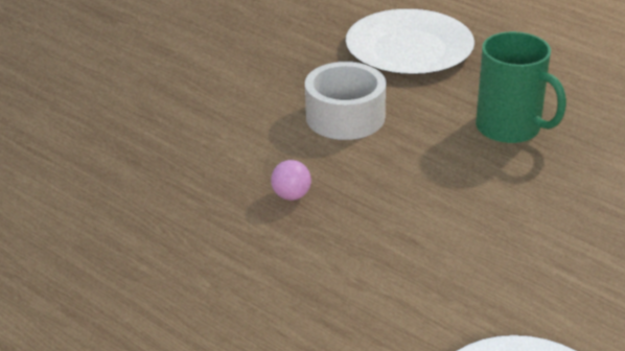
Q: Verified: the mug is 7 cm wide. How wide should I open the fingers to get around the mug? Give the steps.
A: Actual span = 7.0 cm (given)
Answer: 7.0 cm
